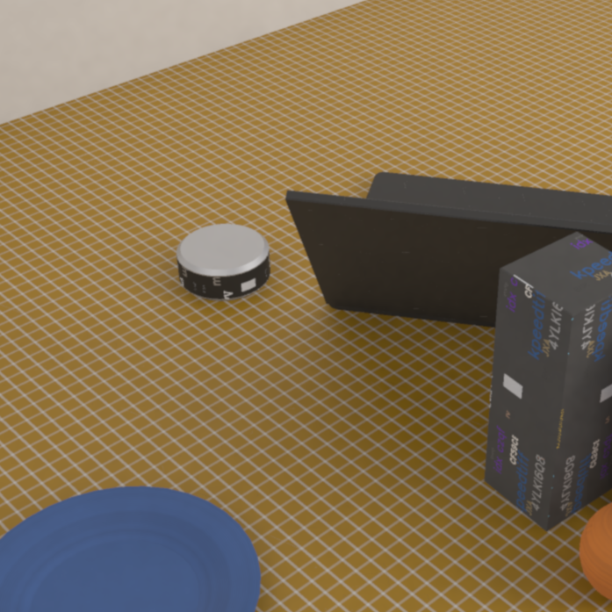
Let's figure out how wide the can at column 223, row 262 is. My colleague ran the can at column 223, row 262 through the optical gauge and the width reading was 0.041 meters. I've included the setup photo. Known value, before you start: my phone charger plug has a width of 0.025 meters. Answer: 0.041 meters.
